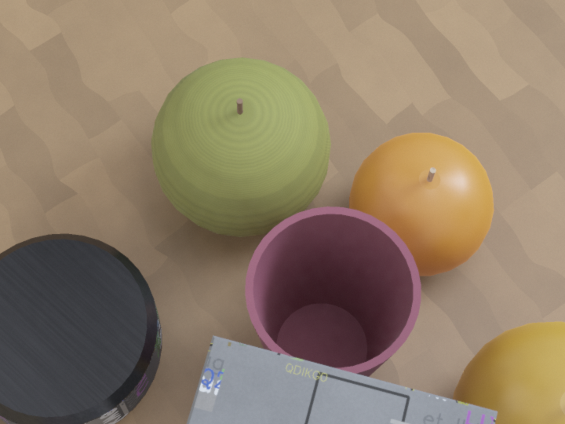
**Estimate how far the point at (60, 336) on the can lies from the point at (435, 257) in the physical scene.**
162 mm

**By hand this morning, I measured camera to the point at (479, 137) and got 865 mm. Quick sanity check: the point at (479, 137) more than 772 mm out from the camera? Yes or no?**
yes

